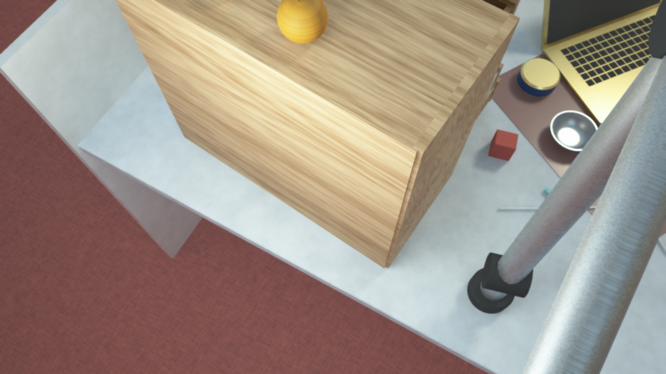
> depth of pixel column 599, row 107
The depth is 1.123 metres.
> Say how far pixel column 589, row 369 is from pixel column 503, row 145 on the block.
0.727 metres or so.
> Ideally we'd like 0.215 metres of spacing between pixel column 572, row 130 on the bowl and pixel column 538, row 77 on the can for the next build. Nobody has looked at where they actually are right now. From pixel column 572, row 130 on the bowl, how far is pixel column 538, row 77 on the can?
Around 0.134 metres.
